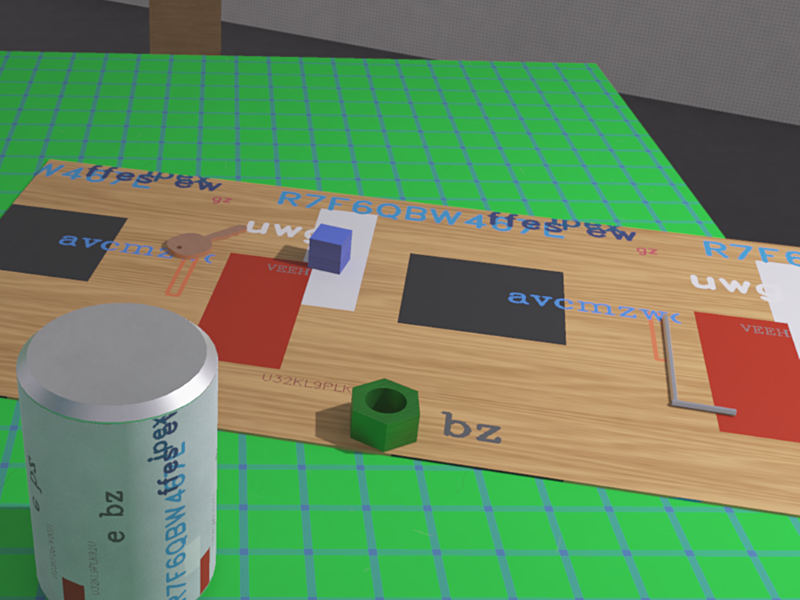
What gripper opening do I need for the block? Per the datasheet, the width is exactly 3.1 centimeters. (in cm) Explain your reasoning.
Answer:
True size: about 3.1 cm (your figure)
Answer: 3.1 cm
